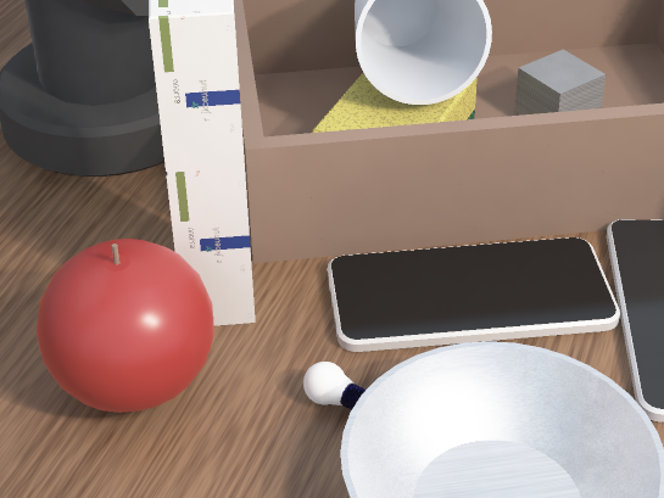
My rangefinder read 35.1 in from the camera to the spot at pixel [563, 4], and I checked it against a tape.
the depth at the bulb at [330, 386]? 25.2 in
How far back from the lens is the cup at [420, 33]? 33.4 in
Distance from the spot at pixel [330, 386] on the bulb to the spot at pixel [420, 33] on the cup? 11.9 in
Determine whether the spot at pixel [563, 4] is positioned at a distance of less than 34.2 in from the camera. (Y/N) N
